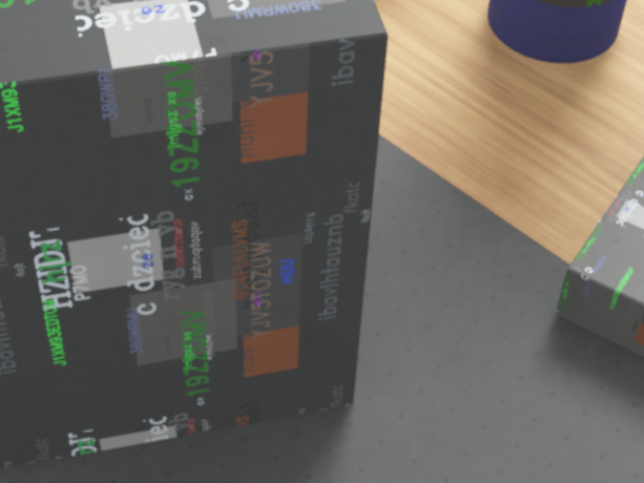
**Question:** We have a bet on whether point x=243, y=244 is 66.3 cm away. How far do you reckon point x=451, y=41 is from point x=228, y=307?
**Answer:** 29.8 cm

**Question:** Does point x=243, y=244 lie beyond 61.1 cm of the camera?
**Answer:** no

